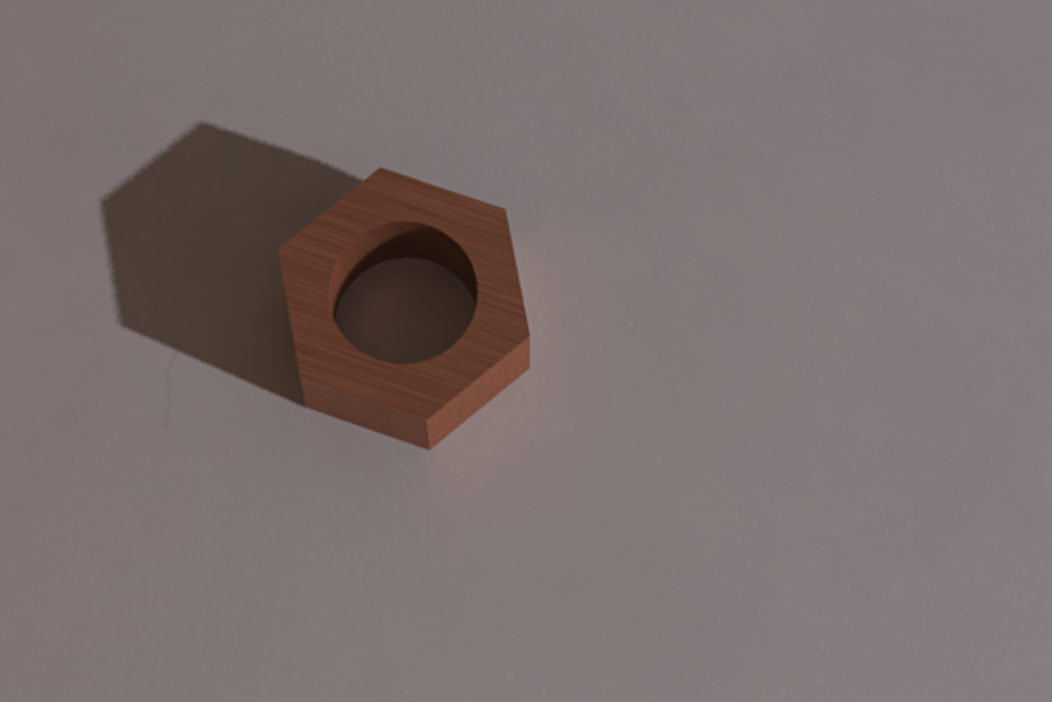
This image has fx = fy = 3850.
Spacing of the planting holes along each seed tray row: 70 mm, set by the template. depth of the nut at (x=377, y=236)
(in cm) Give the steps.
True span ≈ 3.2 cm
Endpoints: (293, 329), (519, 288)
Span in the image = √((519 - 293)² + (329 - 288)²) = 230 px
Distance = focal length × true span / span in the image = 3850 × 3.2 / 230 = 53.6 cm
